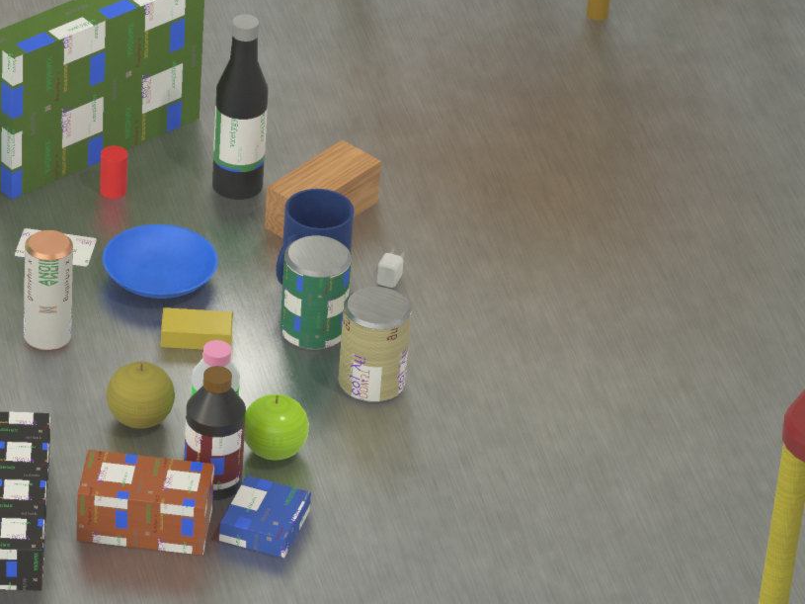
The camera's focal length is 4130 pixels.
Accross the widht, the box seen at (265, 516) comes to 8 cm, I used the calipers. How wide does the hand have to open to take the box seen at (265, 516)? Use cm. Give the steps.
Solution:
Real size = 8.0 cm (as stated)
No estimate is needed, so the answer is 8.0 cm.
